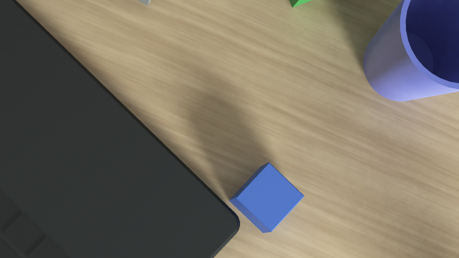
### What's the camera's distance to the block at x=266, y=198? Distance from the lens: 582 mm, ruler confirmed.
The z-distance from the camera to the block at x=266, y=198 is 582 mm.

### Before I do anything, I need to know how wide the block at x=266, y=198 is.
The true width of the block at x=266, y=198 is 30 mm.

